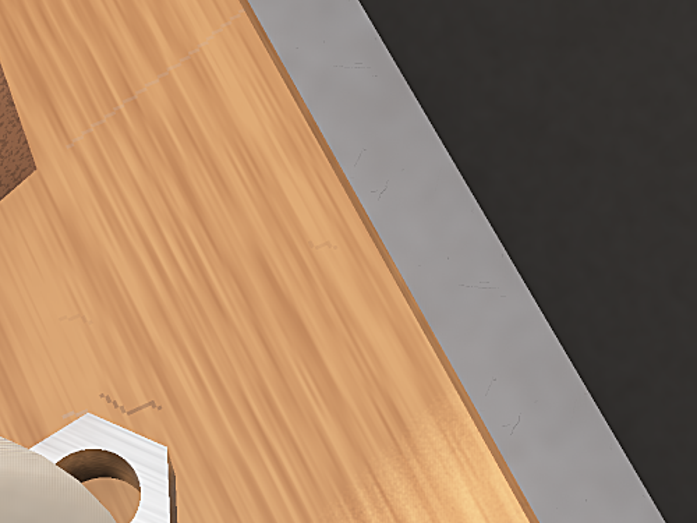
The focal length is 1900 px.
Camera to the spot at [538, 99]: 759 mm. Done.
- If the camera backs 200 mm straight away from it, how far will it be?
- 959 mm
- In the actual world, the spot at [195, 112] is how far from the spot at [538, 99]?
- 467 mm
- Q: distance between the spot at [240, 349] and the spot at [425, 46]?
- 609 mm
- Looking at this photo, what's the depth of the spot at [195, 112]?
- 305 mm
